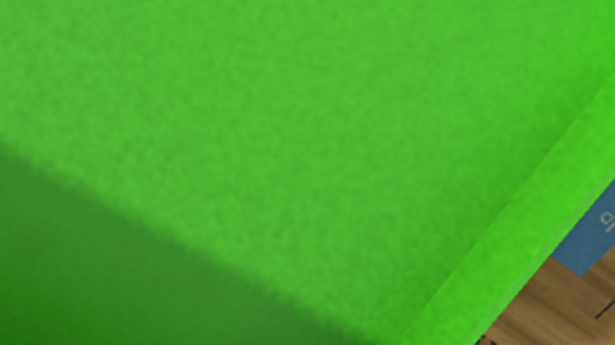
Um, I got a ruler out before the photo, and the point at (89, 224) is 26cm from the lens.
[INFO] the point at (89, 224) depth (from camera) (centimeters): 26
